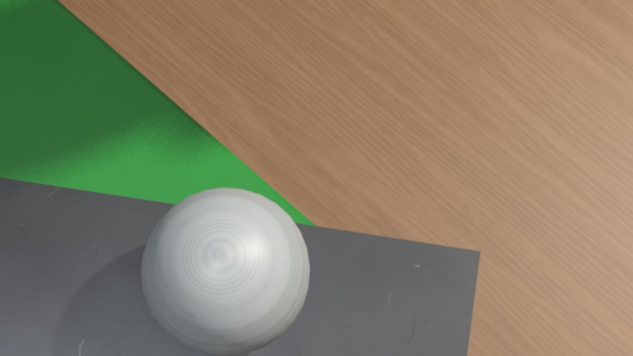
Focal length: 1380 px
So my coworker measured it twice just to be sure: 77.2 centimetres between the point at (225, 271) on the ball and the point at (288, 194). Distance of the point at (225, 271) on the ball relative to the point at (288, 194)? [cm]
The straight-line distance between the point at (225, 271) on the ball and the point at (288, 194) is 77.2 centimetres.
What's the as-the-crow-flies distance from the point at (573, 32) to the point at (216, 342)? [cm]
From the point at (573, 32) to the point at (216, 342) it is 87.4 centimetres.
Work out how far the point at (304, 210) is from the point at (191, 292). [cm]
Taking depth into account, the point at (304, 210) and the point at (191, 292) are 76.7 centimetres apart.
